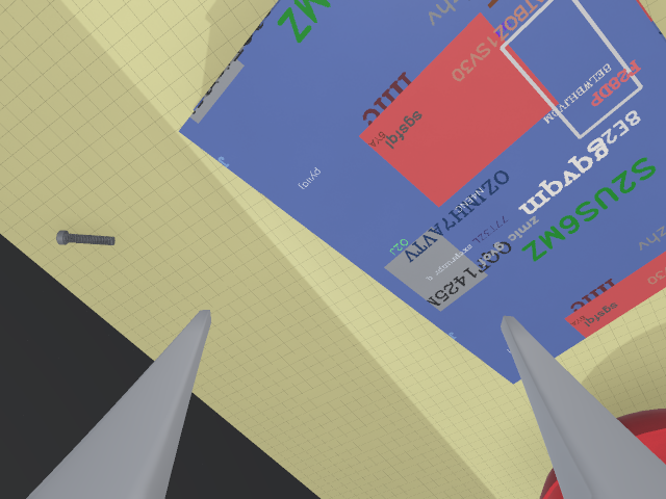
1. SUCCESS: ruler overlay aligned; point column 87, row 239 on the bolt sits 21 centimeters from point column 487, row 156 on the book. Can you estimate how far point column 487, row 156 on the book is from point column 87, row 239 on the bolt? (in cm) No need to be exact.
21 centimeters.
